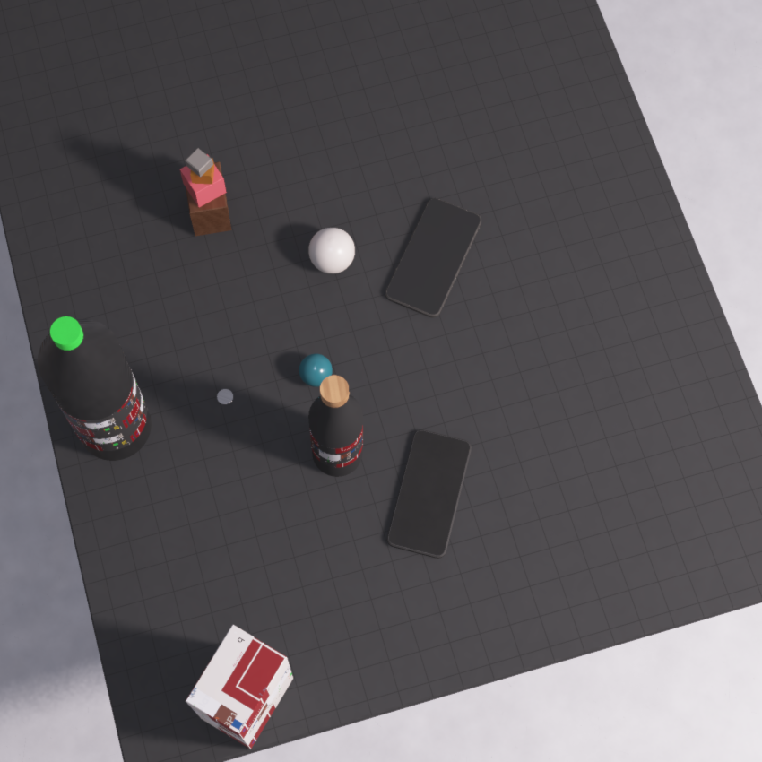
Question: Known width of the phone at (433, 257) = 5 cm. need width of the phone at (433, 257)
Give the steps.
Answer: Actual size = 5.0 cm (your figure)
There's nothing to calculate: the width is 5.0 cm.
